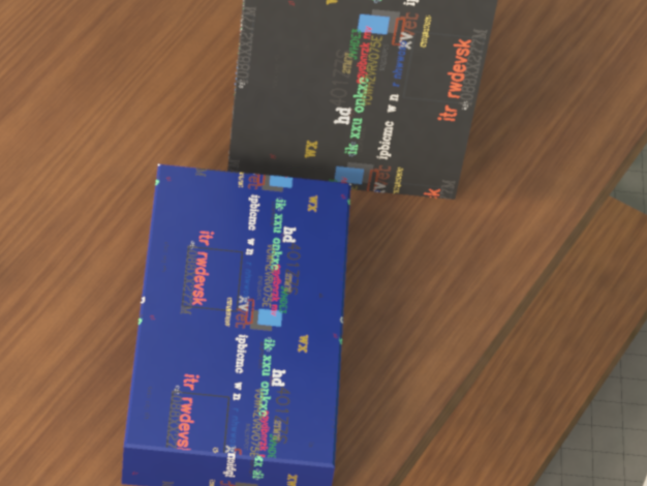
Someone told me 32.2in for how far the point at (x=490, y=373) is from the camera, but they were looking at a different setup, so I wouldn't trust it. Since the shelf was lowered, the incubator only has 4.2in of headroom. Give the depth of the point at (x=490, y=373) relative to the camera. 40.1in
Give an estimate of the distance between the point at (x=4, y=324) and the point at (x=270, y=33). 4.8in
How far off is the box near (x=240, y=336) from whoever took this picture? 29.6in
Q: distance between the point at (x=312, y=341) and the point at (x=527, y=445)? 10.4in
